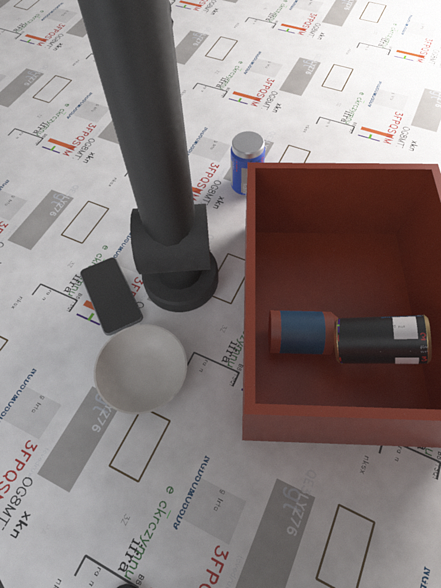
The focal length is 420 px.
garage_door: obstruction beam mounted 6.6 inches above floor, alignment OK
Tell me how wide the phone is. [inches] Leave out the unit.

2.8

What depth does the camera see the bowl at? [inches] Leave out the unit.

26.9

